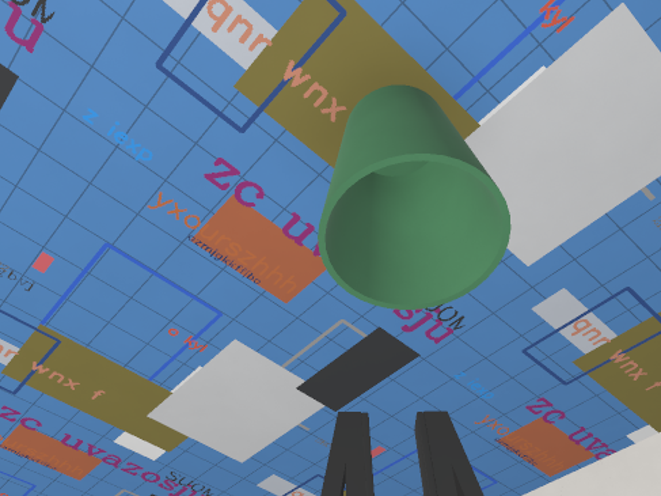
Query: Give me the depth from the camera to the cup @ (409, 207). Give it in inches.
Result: Looks like 11.9 inches.
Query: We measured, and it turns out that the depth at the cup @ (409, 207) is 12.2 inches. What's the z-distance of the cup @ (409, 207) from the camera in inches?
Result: That's 12.2 inches.
